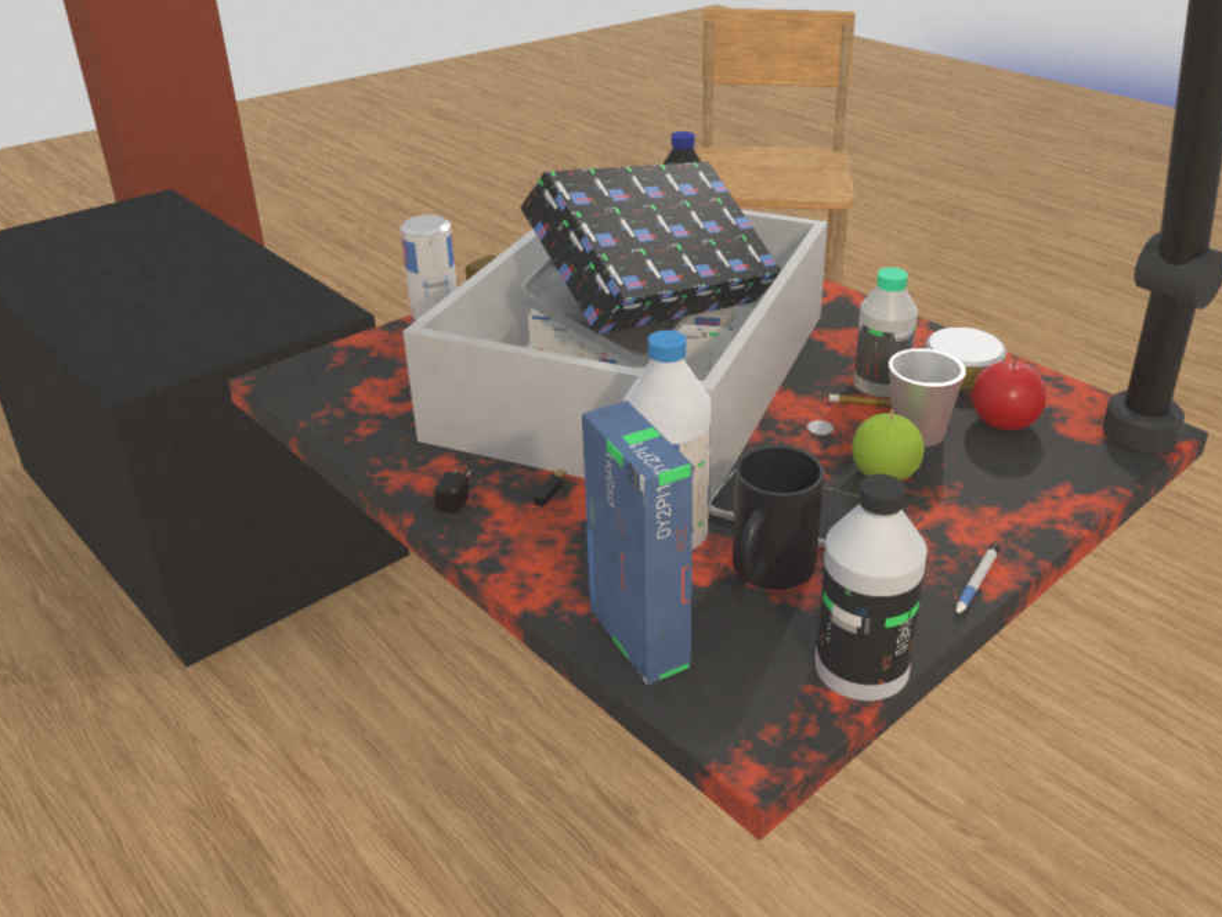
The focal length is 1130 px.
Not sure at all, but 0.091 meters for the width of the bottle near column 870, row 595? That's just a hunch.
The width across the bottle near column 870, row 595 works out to 0.067 meters.
